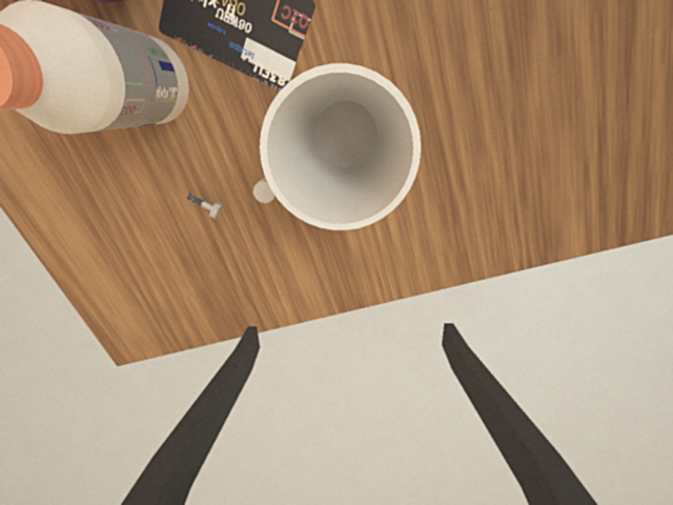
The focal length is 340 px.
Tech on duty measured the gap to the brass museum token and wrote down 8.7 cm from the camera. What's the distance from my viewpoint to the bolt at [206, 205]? roughly 24.9 cm
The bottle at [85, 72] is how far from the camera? roughly 14.4 cm
